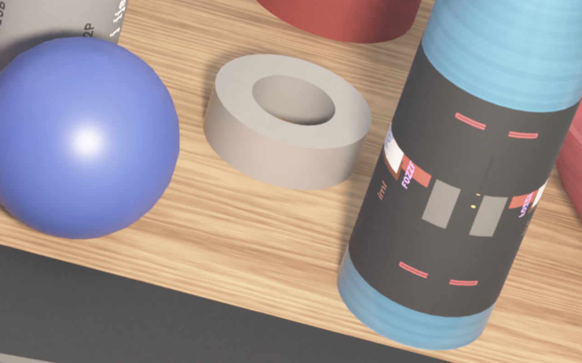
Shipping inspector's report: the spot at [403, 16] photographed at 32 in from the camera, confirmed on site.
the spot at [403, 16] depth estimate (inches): 32
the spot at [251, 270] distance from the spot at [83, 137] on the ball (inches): 3.4
